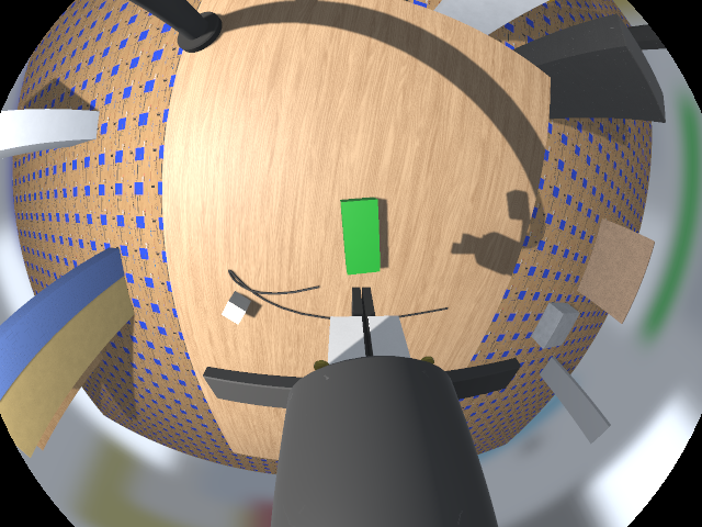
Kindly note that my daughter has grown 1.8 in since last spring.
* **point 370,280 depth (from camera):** 17.9 in
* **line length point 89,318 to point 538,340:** 148.9 in
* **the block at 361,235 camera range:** 15.2 in
